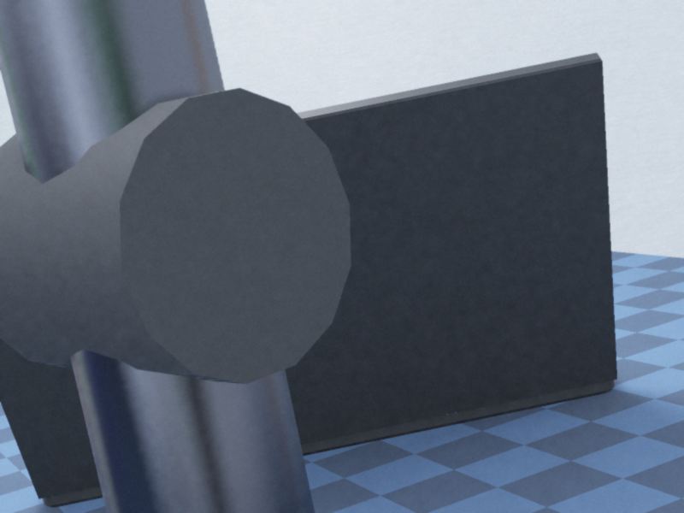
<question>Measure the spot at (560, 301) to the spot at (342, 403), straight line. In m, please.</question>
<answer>~0.122 m</answer>
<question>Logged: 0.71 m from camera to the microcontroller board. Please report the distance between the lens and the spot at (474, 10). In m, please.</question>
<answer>~3.046 m</answer>
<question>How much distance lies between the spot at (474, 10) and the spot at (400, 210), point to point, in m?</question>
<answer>~2.466 m</answer>
